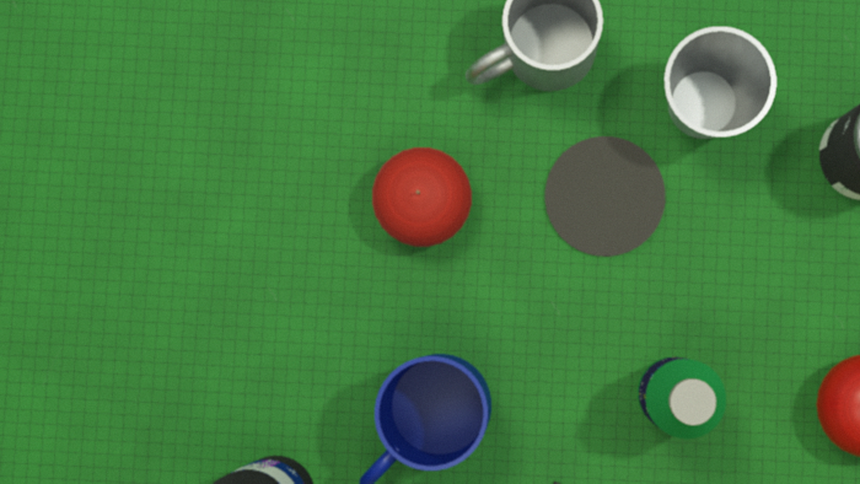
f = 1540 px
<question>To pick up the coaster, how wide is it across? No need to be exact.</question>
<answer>9 cm.</answer>
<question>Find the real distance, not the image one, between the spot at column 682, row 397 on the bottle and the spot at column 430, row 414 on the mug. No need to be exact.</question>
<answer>22 cm.</answer>
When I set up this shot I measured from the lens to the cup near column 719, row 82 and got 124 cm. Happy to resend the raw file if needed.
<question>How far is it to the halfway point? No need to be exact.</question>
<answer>62 cm.</answer>
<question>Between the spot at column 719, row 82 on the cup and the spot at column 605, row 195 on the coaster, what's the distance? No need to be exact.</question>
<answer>13 cm.</answer>
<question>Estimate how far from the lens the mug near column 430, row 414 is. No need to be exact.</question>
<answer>122 cm.</answer>
